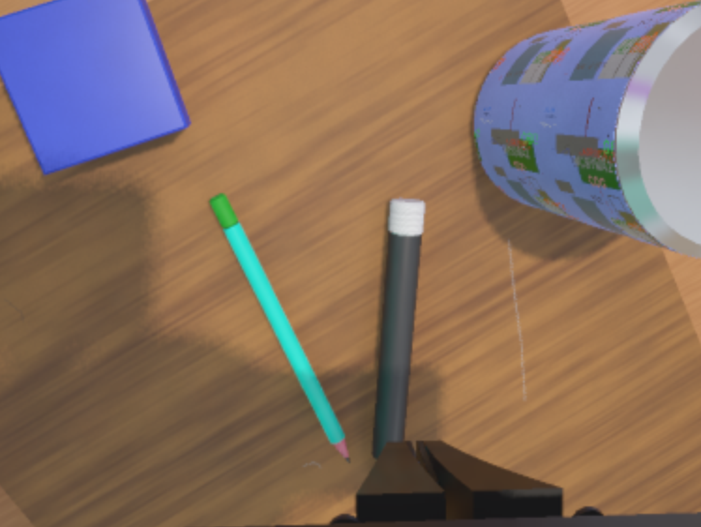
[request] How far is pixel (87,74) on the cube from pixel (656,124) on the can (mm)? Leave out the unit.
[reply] 168
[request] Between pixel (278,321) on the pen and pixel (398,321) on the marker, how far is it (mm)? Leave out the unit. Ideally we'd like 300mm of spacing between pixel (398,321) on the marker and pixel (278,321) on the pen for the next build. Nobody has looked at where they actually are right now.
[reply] 51
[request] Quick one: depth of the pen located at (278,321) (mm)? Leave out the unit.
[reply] 280
